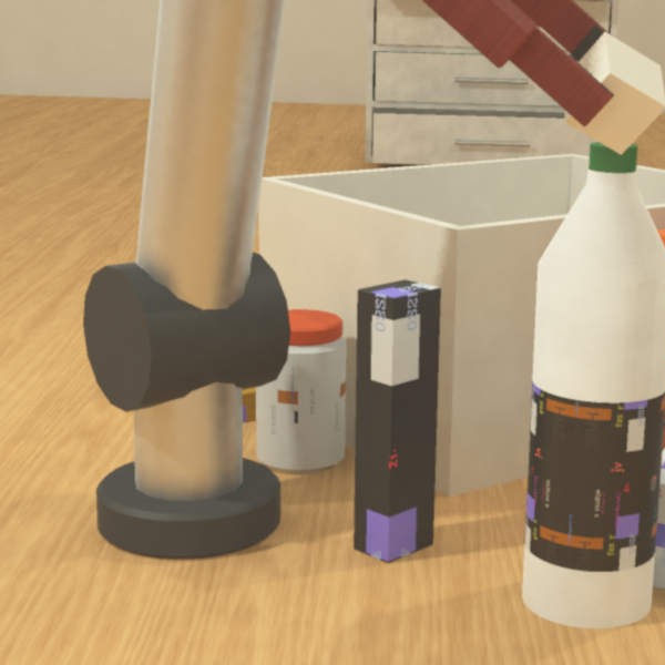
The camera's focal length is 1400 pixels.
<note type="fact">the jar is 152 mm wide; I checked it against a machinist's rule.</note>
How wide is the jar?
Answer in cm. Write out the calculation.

True size ~ 15.2 cm (from the question)
Answer: 15.2 cm
